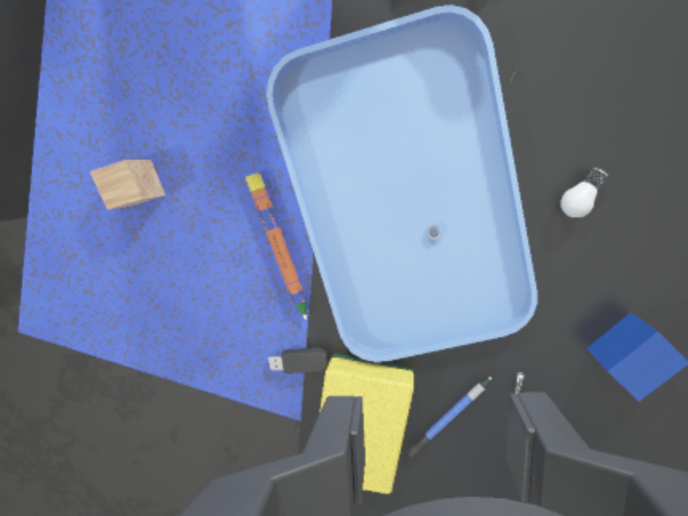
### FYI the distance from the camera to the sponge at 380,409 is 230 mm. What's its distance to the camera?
230 mm.

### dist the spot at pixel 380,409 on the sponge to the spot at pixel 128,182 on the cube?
184 mm.

